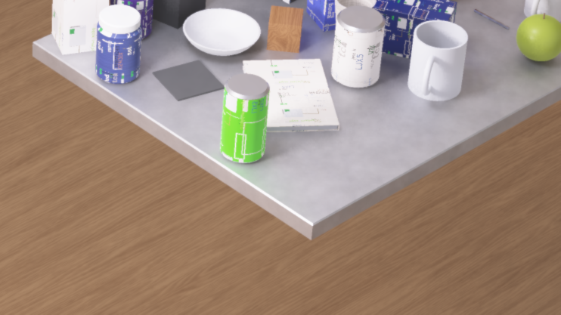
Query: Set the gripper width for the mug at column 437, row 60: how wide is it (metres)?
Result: 0.08 meters
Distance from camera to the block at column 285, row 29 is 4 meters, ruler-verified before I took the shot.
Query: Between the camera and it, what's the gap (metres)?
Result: 4 meters
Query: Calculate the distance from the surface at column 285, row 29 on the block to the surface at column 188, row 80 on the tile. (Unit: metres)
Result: 0.19 meters
